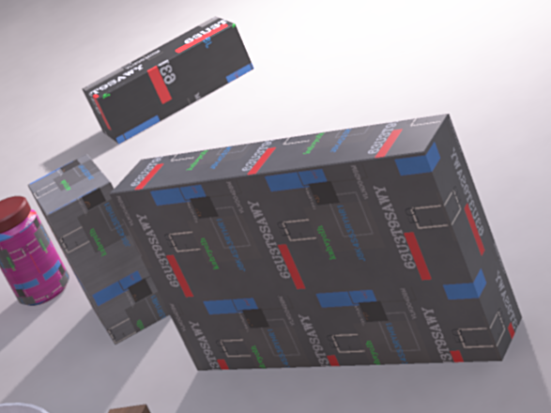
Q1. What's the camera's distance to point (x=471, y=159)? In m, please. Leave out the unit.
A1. 1.324

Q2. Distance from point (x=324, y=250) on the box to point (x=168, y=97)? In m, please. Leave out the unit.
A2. 0.758

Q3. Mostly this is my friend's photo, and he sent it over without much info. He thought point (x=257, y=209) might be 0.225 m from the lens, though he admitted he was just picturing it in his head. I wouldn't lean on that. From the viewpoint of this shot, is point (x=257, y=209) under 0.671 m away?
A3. Nope

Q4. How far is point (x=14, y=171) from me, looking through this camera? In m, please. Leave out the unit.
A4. 1.8

